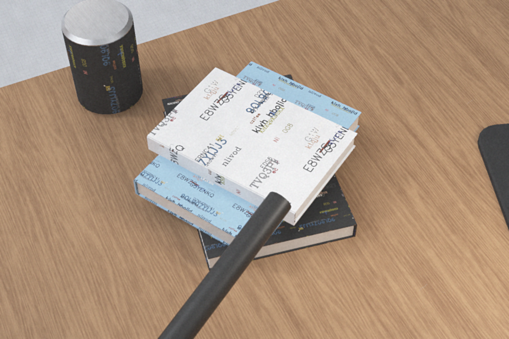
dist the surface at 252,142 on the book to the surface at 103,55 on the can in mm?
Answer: It comes to 181 millimeters.
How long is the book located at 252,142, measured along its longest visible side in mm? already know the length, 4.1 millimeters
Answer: I think there's been a mix-up: it looks like 173 millimeters, not 4.1 millimeters.
